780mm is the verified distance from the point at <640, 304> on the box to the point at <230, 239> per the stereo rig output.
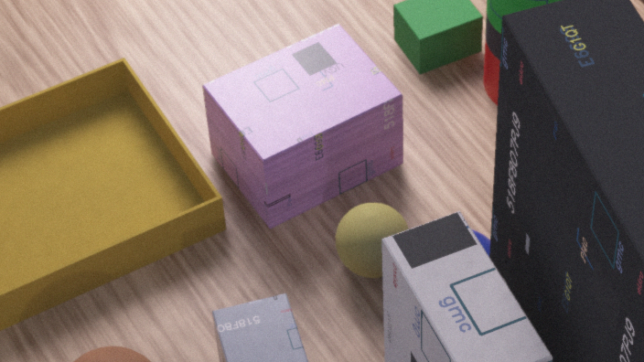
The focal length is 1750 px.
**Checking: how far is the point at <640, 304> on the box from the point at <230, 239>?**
780mm.

